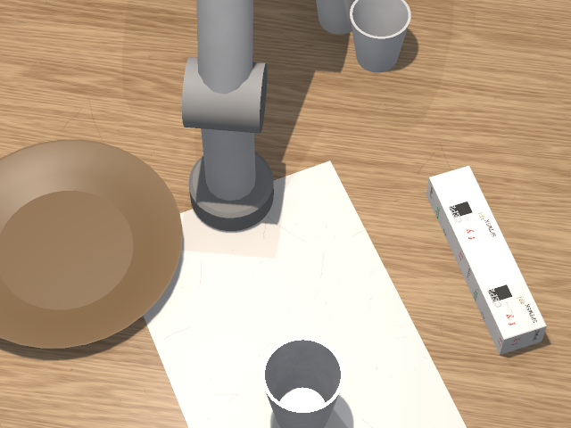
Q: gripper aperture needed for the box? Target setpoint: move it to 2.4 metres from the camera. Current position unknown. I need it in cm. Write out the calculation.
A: Depth ≈ 146.3 cm
Endpoints: (461, 270), (508, 248)
Span in the image = √((508 - 461)² + (270 - 248)²) = 52 px
Focal length ≈ 1430 px
Physical span = depth · span in the image / focal length = 146.3 · 52 / 1430 = 5.3 cm
